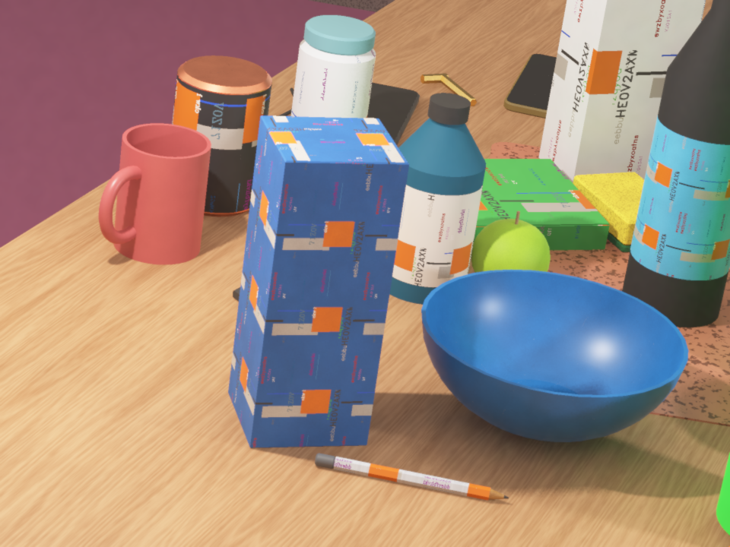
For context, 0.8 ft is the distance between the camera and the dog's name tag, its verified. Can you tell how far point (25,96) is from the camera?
about 11.6 ft
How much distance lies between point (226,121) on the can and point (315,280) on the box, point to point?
about 1.1 ft
